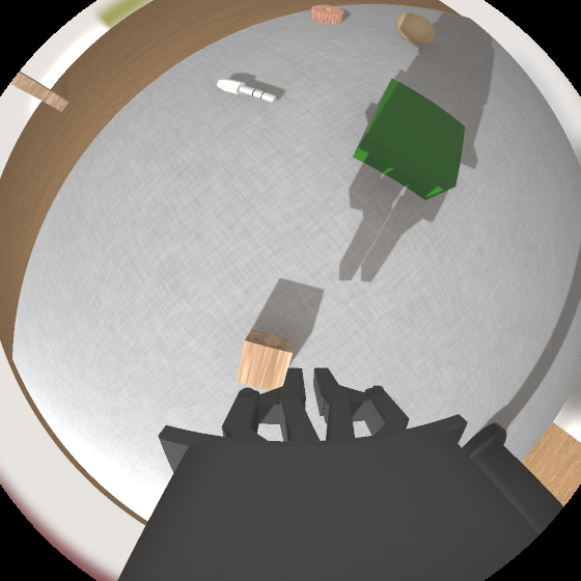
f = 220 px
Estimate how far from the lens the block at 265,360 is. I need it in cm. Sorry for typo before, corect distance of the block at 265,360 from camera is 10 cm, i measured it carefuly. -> 10 cm, as you mentioned.
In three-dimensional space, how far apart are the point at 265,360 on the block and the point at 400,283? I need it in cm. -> I get 8.5 cm.
